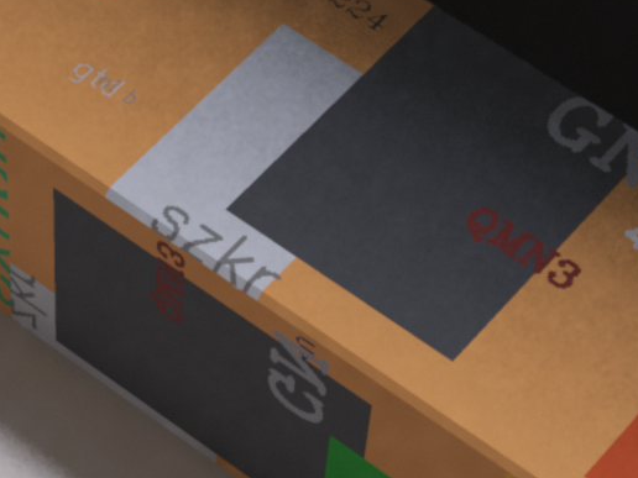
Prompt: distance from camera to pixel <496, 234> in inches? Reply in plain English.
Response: The distance from the camera to pixel <496, 234> is 12.1 inches.

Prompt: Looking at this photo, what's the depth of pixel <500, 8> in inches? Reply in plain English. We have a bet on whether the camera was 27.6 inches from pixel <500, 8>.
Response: The range from the camera to pixel <500, 8> is 13.8 inches.

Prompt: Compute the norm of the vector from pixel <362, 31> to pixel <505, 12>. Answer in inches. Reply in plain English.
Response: From pixel <362, 31> to pixel <505, 12> it is 1.4 inches.

